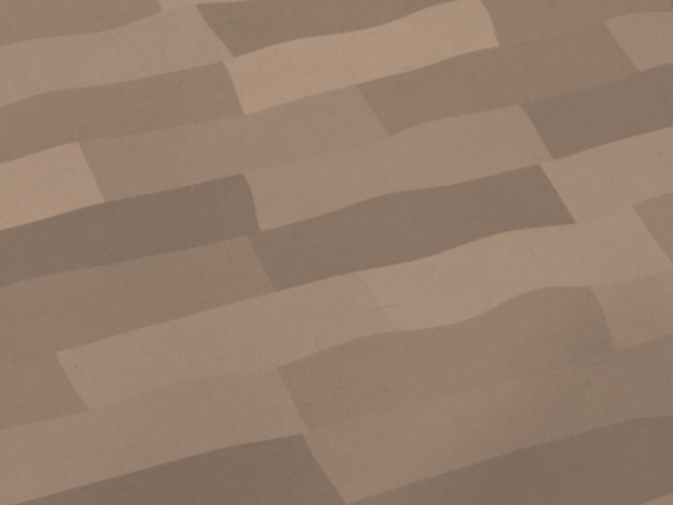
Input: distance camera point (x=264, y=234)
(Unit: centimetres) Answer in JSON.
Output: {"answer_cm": 90.2}
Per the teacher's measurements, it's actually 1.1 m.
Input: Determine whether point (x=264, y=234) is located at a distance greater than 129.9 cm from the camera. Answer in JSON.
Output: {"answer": false}
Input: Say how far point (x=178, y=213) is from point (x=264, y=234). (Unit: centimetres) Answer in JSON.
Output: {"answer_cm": 4}
